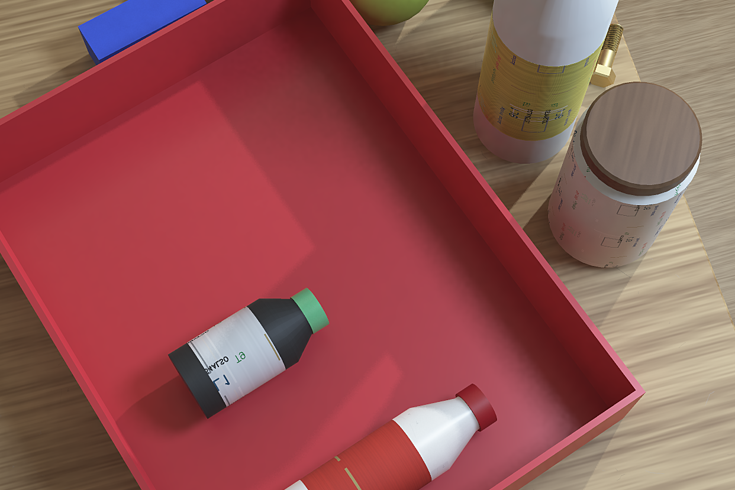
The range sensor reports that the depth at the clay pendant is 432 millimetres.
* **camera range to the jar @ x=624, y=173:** 783 millimetres
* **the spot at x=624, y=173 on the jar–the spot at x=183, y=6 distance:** 363 millimetres
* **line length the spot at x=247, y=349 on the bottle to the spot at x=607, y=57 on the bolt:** 359 millimetres
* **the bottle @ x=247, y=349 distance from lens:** 835 millimetres
